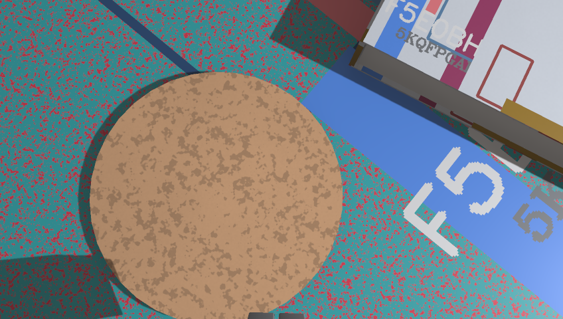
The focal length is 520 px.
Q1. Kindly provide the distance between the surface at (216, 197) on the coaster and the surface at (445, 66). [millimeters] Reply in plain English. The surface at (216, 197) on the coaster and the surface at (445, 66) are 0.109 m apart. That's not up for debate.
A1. The stated value is 109 millimetres.

